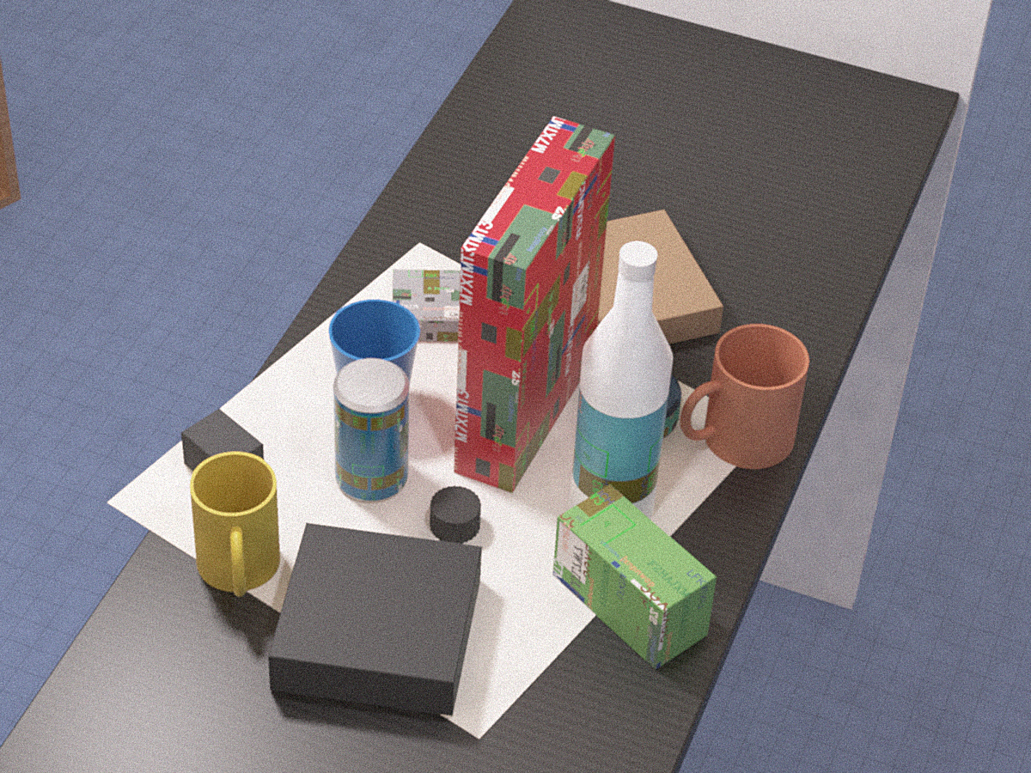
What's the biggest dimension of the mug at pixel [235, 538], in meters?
0.13 metres.

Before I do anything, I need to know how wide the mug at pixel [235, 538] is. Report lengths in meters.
0.07 metres.

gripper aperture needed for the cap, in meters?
0.04 metres.

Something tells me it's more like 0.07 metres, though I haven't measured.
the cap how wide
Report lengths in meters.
0.04 metres.

